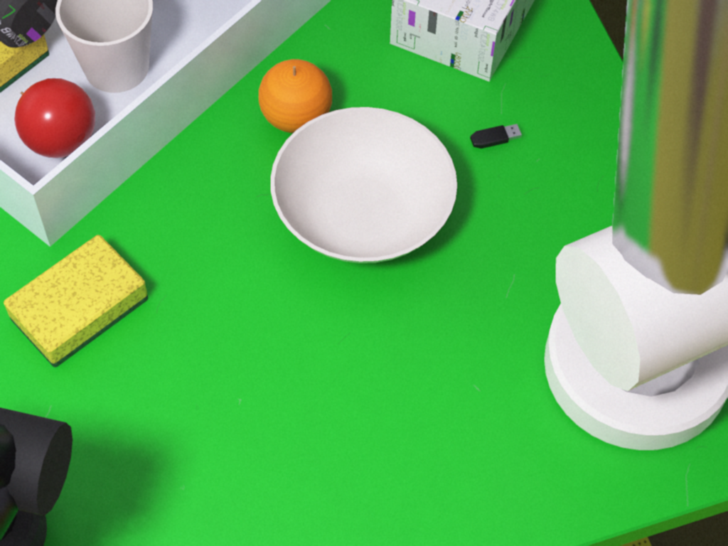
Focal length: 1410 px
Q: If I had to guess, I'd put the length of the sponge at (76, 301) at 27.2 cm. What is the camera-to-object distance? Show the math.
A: Real size ≈ 9.5 cm
Opposite edges: (26, 336), (126, 262)
Size in pixels = √((126 − 26)² + (336 − 262)²) = 124 px
Distance from the camera = focal length × real size / size in pixels = 1410 × 9.5 / 124 = 108.0 cm
